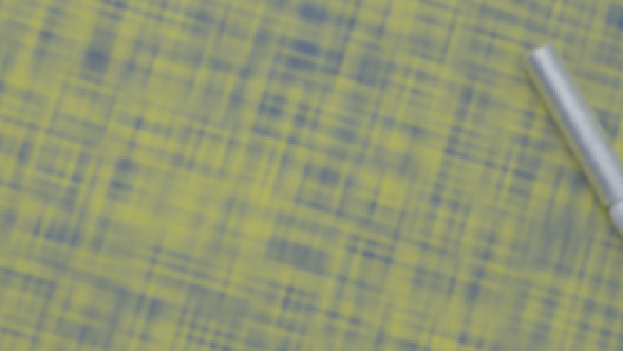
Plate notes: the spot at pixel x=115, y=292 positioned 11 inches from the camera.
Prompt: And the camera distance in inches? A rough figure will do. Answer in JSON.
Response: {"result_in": 11}

